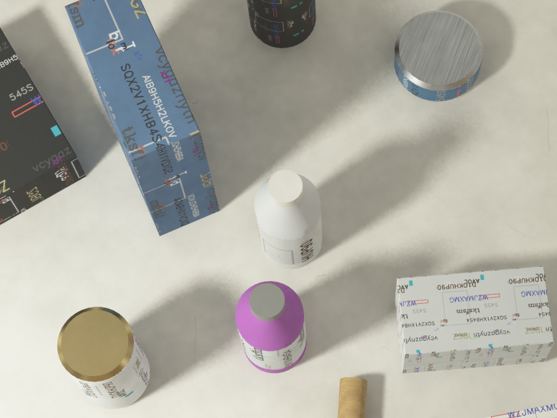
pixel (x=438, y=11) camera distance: 4.9 ft
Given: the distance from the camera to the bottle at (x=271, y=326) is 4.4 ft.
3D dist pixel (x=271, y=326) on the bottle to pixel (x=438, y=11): 1.3 ft
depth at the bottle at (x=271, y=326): 4.4 ft
